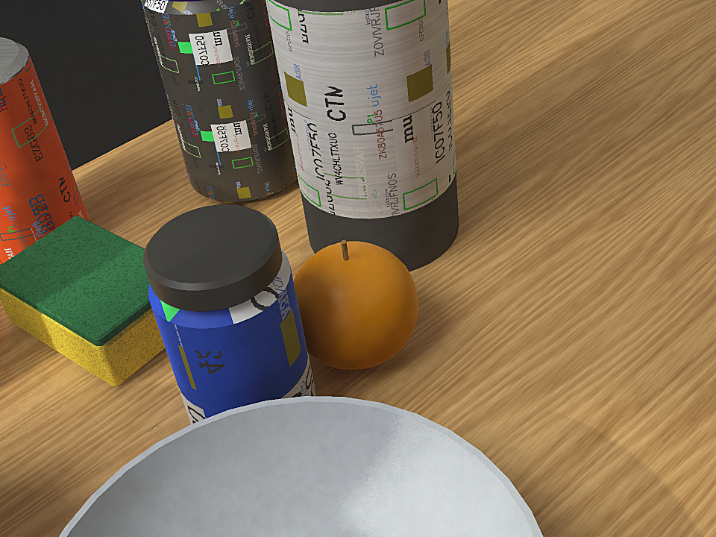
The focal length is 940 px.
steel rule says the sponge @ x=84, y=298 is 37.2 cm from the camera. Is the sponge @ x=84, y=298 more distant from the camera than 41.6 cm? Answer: No.
